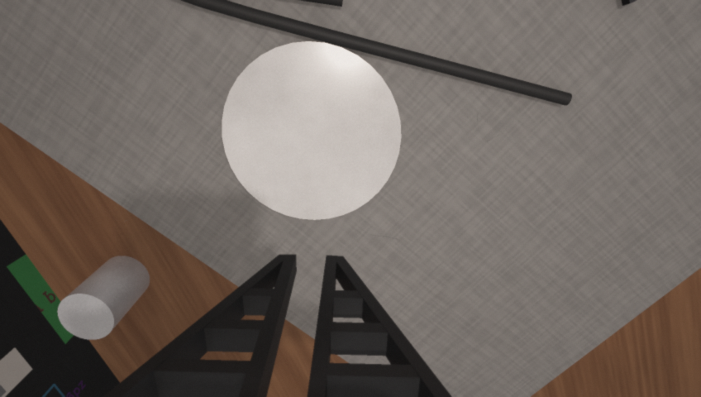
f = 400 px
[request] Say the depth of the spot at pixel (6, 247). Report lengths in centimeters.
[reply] Around 52.9 cm
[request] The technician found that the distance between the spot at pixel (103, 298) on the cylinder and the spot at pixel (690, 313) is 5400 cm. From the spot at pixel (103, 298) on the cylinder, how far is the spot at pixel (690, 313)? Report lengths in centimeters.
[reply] Roughly 36.2 cm. The 5400 cm figure must have the wrong number or unit.
